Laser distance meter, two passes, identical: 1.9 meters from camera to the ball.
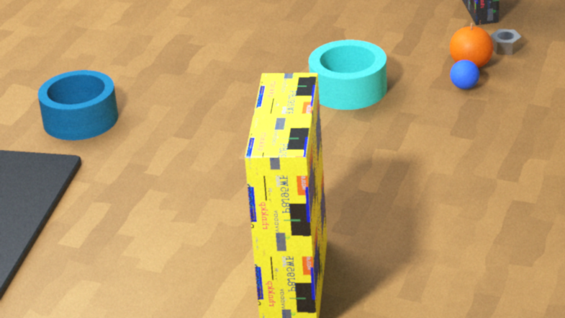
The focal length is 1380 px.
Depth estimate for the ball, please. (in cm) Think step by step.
Depth = 190.0 cm, as given
There's nothing to calculate: the depth is 190.0 cm.
